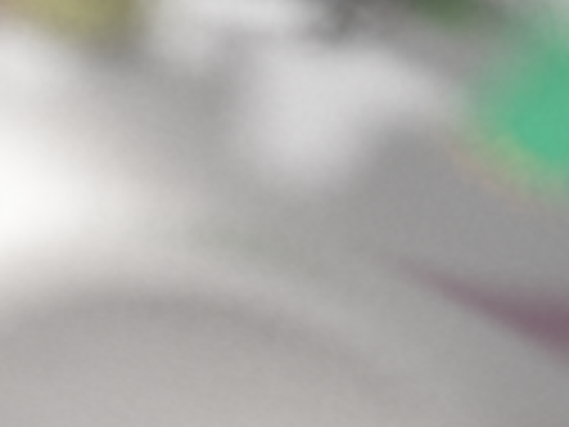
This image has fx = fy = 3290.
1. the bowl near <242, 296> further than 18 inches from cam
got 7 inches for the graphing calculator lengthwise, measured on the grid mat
No.
